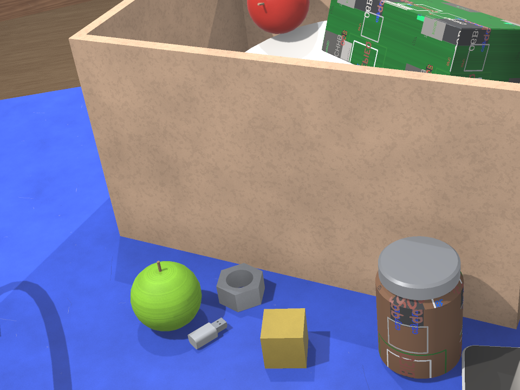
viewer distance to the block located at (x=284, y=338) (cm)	67
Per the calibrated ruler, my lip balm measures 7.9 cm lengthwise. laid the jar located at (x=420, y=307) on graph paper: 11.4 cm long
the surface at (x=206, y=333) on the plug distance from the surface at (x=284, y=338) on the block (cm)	8.4
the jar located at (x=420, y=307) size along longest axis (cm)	11.4
